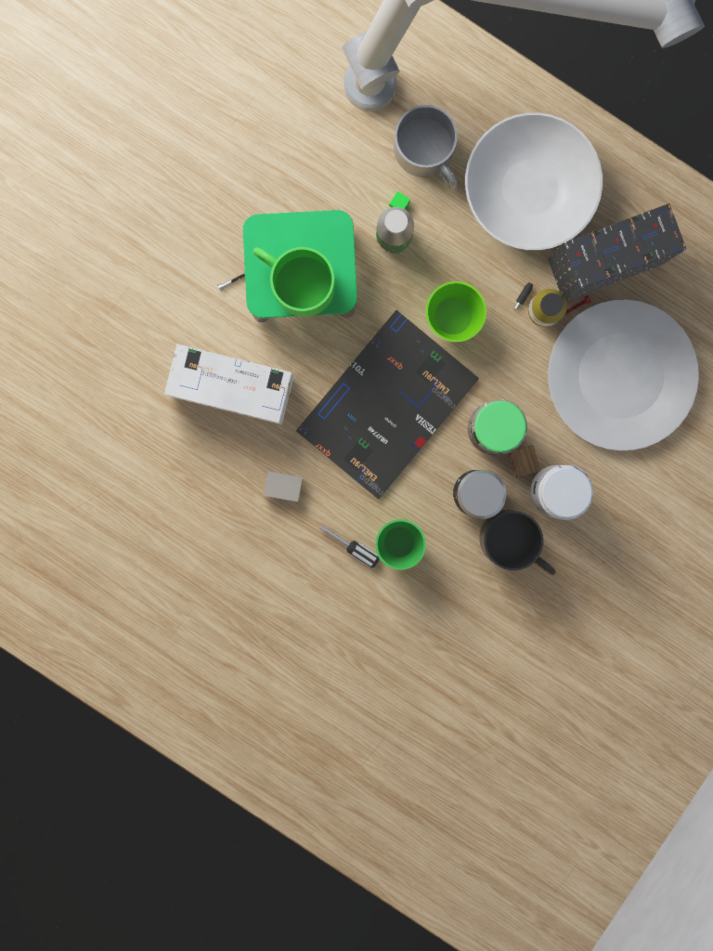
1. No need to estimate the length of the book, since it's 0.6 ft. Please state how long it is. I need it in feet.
0.6
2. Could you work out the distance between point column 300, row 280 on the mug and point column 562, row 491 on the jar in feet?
1.2
